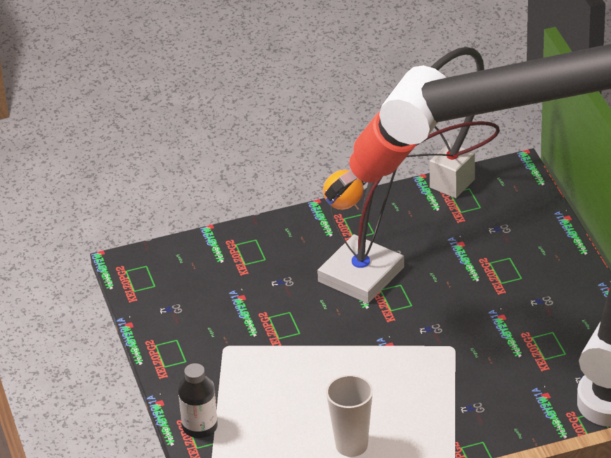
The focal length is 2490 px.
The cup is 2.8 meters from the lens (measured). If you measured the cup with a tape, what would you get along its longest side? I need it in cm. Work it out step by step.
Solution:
Distance from the camera ≈ 280.0 cm, as given
Endpoints: (349, 375), (349, 456)
Size in pixels = 456 - 375 = 81 px
Real size = distance from the camera · size in pixels / focal length = 280.0 · 81 / 2490 = 9.1 cm
